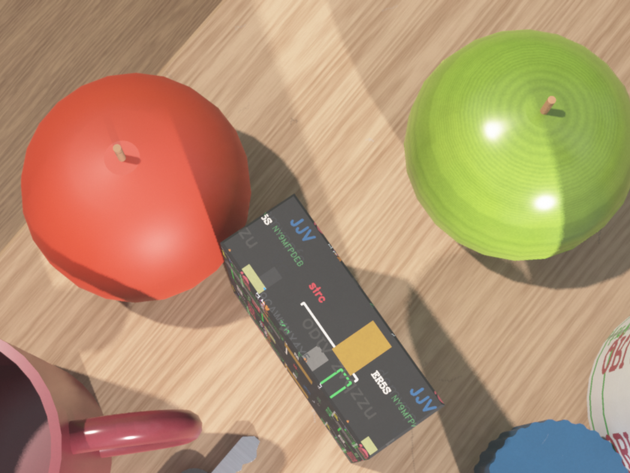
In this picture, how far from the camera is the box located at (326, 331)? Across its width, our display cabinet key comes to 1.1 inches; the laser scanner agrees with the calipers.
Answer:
12.2 inches
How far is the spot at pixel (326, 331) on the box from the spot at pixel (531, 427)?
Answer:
3.7 inches
